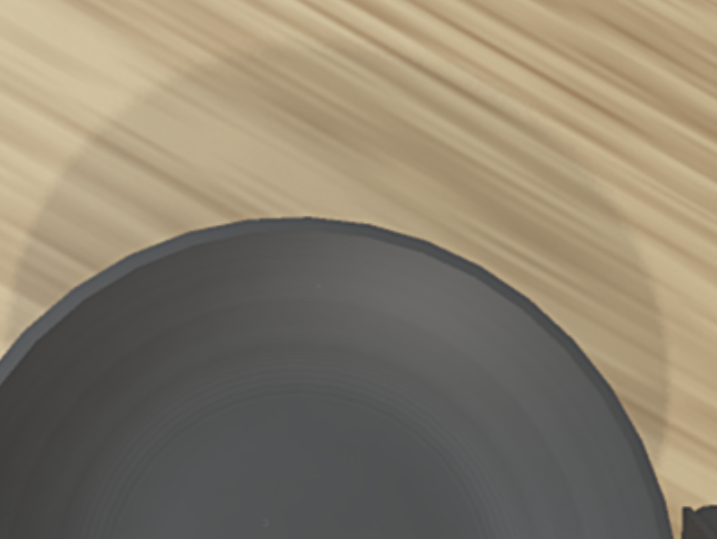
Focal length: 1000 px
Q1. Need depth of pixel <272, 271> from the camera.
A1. Somewhere near 203mm.

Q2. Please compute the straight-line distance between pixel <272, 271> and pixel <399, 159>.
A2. About 53mm.

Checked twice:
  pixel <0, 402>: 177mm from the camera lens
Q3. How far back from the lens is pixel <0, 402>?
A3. Based on your figure, 177mm.

